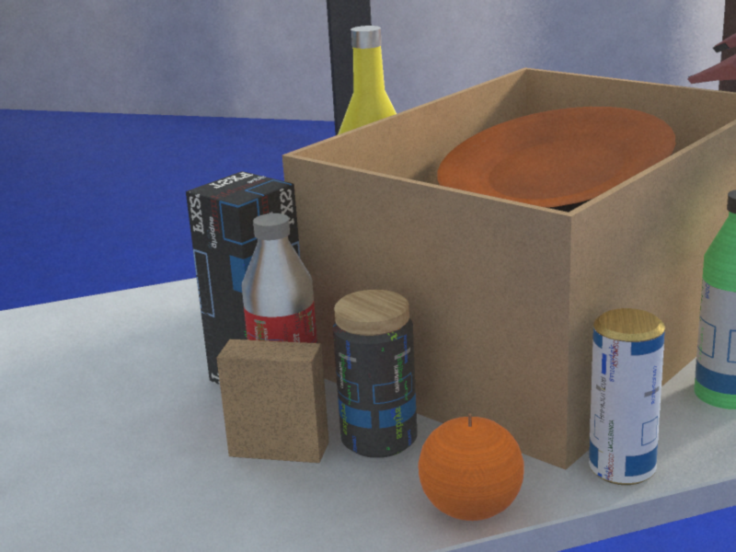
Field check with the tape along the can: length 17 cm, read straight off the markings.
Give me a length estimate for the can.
17 cm

